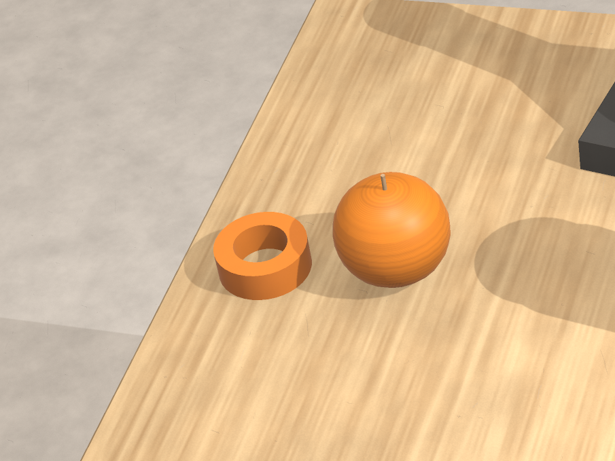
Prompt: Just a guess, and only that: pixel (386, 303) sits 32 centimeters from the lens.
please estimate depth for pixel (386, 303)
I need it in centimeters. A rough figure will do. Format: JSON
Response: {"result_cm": 115}

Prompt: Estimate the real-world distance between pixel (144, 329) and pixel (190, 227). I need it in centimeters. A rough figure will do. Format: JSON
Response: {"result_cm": 18}

